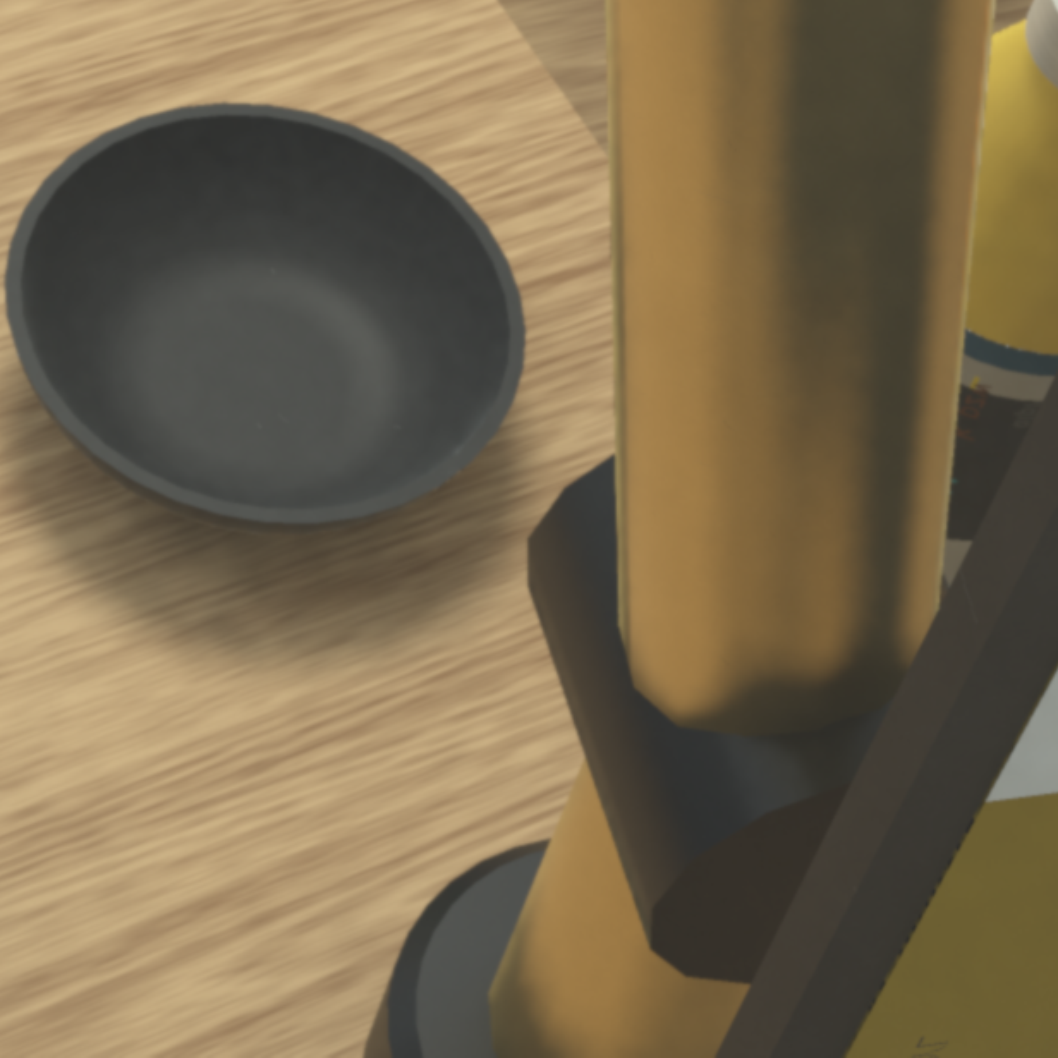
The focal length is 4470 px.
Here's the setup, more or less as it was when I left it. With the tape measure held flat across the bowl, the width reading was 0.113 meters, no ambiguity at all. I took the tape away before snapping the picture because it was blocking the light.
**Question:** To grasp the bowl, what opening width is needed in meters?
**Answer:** 0.113m

